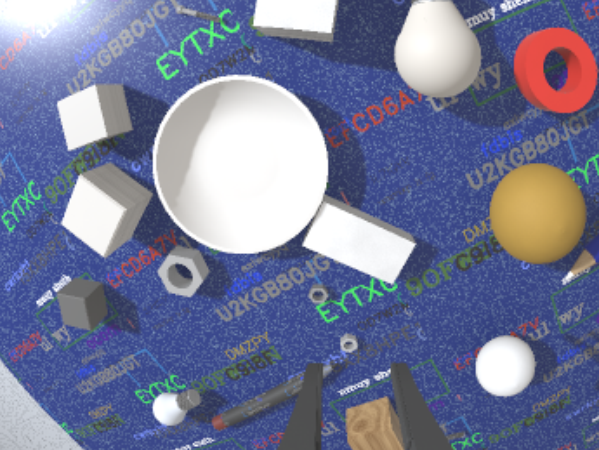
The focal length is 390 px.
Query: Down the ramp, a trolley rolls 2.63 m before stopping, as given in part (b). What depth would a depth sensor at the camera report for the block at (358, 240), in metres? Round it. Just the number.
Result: 0.26
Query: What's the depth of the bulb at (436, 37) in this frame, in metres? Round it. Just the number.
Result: 0.18
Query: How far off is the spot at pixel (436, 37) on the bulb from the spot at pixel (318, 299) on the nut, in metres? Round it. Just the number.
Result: 0.2
